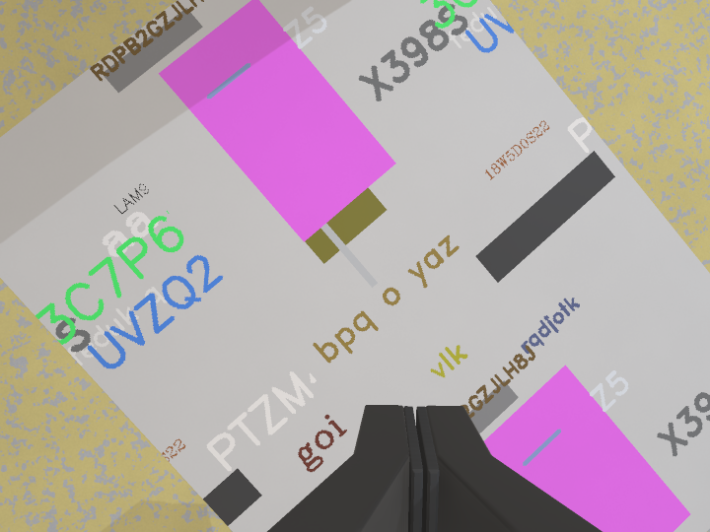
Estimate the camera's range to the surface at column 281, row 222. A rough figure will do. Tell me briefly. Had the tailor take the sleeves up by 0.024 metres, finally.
Somewhere near 0.21 metres.
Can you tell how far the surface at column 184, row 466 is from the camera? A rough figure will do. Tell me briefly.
Roughly 0.2 metres.
